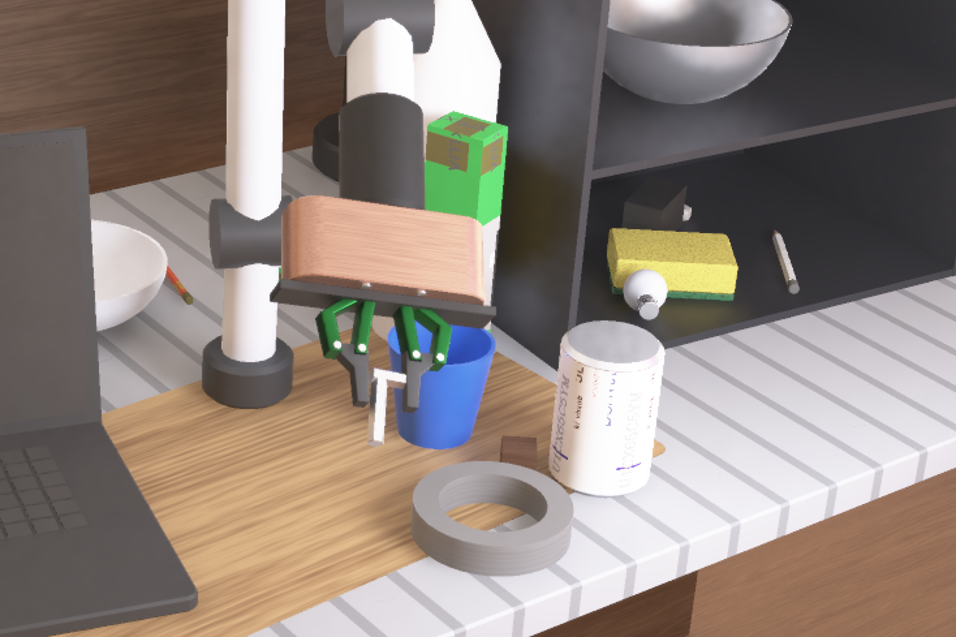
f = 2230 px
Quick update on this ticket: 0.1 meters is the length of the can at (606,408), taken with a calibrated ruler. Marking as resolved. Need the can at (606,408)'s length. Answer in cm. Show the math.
Real size = 10.0 cm (given)
No estimate is needed, so the answer is 10.0 cm.
